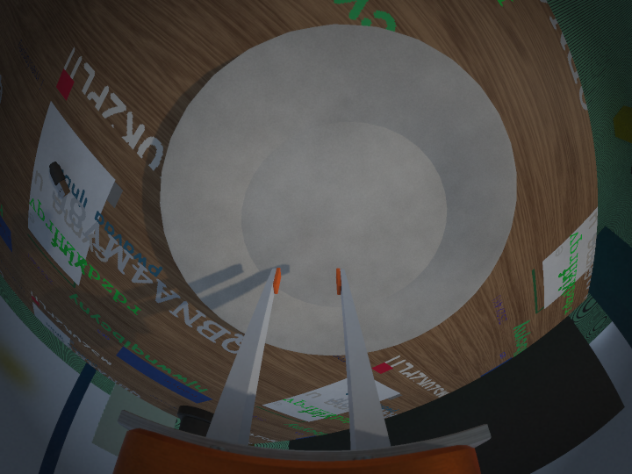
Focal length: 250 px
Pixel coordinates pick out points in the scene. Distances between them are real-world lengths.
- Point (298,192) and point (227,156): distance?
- 4.3 centimeters
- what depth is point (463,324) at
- 20.8 centimeters
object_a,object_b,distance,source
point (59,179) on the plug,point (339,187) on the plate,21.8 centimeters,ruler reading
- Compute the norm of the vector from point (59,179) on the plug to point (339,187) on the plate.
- 21.8 centimeters
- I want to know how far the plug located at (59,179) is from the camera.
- 11.9 centimeters
